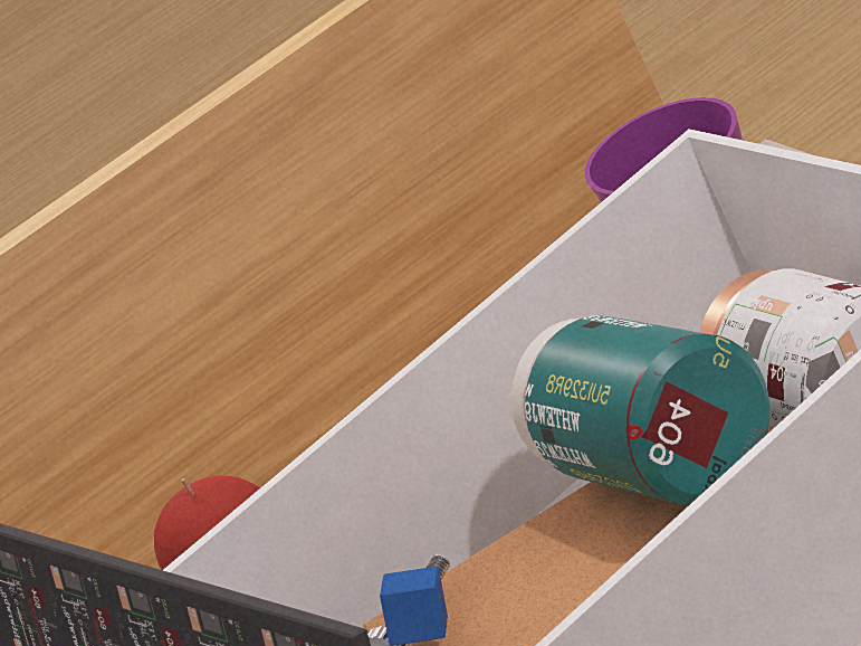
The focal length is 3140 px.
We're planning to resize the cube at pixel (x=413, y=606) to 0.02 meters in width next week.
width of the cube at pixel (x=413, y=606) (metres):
0.03
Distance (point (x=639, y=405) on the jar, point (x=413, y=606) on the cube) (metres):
0.14
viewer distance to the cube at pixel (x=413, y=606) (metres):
1.47
